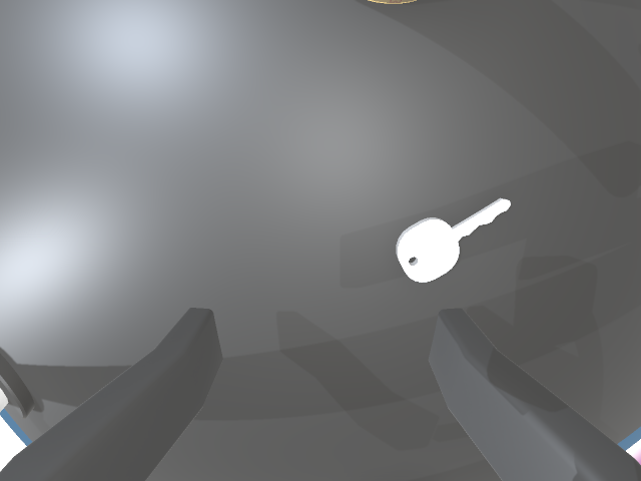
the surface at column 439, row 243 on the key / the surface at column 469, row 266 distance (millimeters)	22
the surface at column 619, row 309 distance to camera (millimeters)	137
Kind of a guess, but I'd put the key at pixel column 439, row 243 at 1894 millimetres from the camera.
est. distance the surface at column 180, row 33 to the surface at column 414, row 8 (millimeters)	92
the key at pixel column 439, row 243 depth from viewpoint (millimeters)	118
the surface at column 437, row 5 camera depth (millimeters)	89
